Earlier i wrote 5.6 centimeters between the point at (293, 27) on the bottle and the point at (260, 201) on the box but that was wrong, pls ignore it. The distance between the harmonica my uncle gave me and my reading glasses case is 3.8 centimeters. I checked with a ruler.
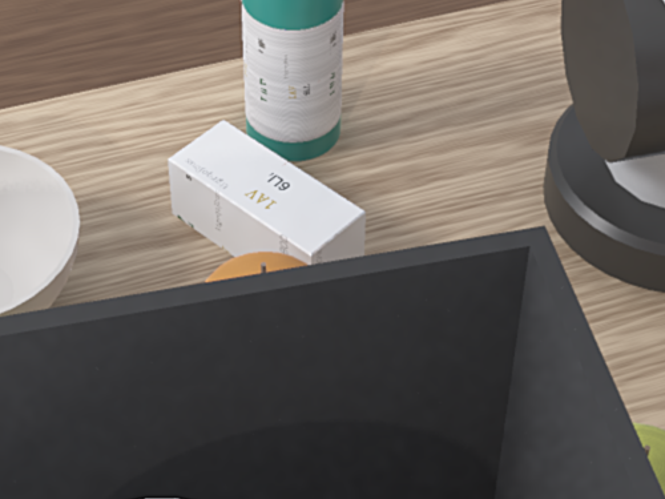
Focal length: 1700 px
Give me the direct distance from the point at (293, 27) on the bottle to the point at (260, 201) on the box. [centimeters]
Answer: 9.1
